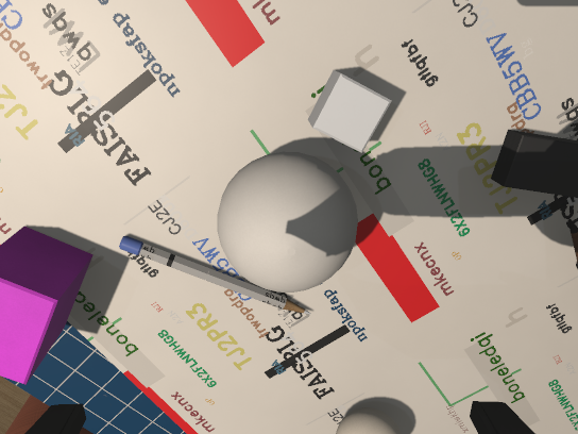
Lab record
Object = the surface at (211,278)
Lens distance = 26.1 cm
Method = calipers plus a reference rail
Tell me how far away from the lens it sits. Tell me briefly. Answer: Based on your figure, 26.1 cm.
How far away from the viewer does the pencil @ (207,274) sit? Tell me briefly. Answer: Depth: 26 cm.
